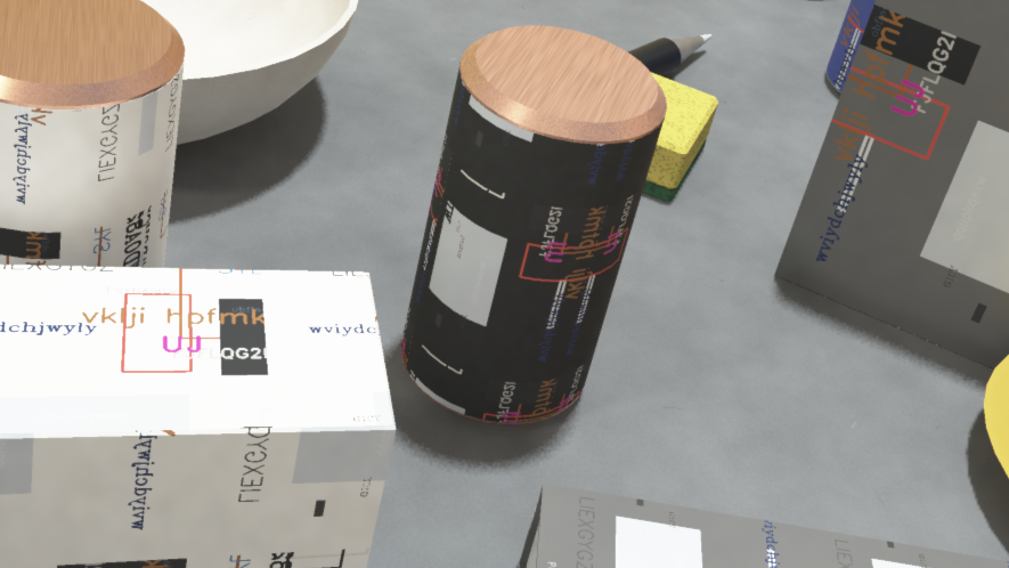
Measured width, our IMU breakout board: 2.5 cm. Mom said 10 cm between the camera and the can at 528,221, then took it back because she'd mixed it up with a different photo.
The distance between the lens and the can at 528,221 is 42 cm.
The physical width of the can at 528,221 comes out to 6 cm.
